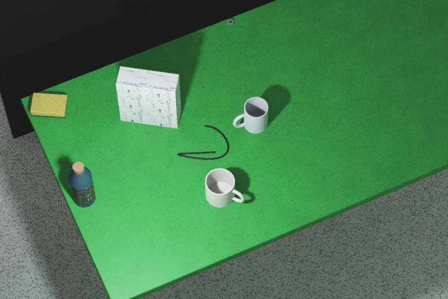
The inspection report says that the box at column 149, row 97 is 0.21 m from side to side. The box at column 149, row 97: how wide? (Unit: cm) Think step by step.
Real span = 21.0 cm, as given
So the width is 21.0 cm.
